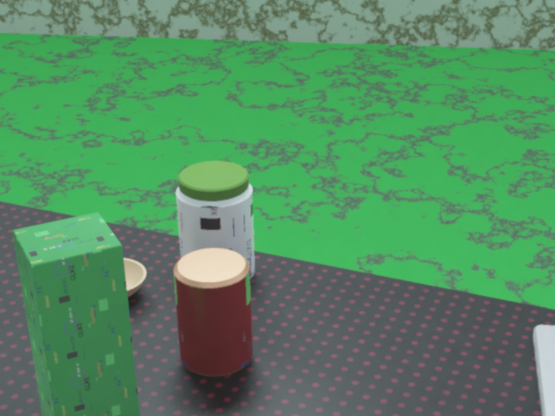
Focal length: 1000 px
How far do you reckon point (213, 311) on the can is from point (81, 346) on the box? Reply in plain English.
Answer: The 3D distance between point (213, 311) on the can and point (81, 346) on the box comes to 7.2in.
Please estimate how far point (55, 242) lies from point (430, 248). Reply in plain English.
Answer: The Euclidean distance from point (55, 242) to point (430, 248) measures 76.2in.
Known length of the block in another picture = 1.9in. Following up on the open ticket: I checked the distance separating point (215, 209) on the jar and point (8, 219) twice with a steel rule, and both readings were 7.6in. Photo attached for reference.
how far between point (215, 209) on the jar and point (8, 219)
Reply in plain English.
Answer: Taking depth into account, point (215, 209) on the jar and point (8, 219) are 7.6in apart.
